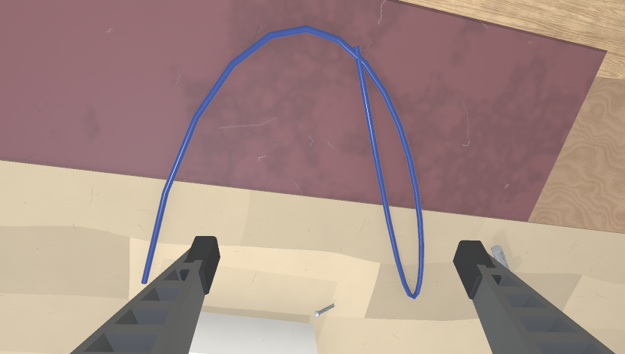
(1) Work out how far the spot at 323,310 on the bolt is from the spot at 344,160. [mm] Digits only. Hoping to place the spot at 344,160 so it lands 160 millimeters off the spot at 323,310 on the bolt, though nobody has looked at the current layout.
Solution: 128
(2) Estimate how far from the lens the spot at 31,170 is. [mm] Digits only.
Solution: 209
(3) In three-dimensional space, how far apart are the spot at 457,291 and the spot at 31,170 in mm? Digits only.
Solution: 325
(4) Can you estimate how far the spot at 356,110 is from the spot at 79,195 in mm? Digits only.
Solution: 189
